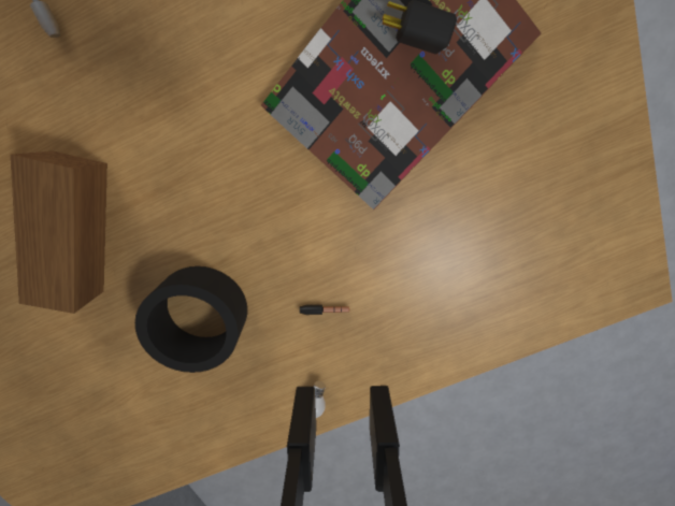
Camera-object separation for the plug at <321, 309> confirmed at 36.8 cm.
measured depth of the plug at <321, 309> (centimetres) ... 36.8
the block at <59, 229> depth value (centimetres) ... 29.4
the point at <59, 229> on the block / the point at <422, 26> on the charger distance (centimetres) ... 33
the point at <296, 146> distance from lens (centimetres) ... 32.3
